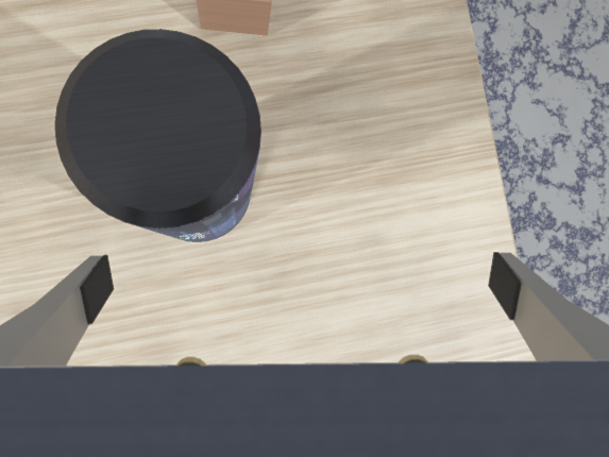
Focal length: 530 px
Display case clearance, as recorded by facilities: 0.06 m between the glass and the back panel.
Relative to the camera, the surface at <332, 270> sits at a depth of 0.28 m.
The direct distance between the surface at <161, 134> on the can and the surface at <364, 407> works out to 0.09 m.
